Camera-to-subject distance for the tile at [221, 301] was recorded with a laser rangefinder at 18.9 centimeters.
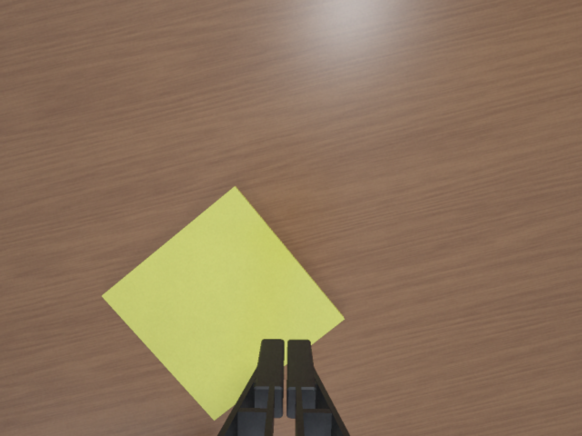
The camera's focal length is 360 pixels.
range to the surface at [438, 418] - 20.2 centimeters.
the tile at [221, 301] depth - 18.9 centimeters.
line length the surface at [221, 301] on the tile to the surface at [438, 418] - 14 centimeters.
